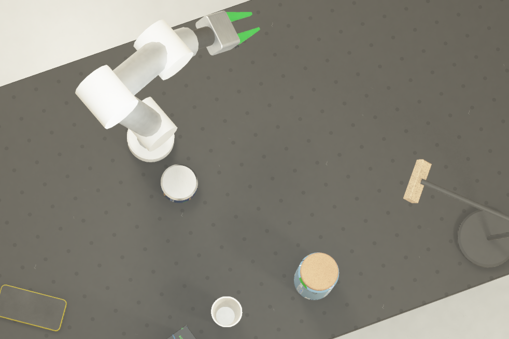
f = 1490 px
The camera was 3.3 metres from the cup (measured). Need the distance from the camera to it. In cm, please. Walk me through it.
Distance = 330.0 cm (given)
Answer: 330.0 cm
